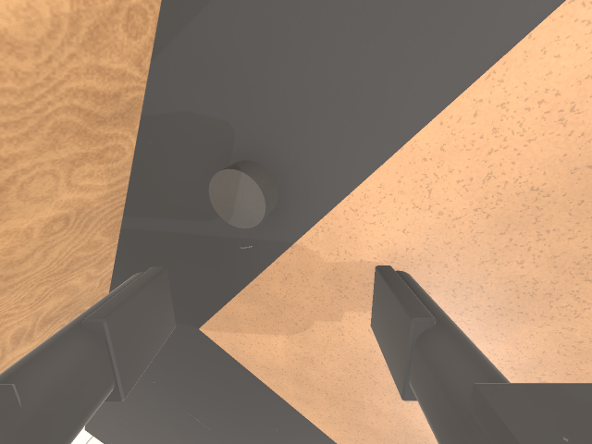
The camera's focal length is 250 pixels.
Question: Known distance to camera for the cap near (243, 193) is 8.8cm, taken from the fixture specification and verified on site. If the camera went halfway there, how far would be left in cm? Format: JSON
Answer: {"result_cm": 4.4}

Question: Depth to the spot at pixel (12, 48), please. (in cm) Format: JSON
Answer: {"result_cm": 14.8}

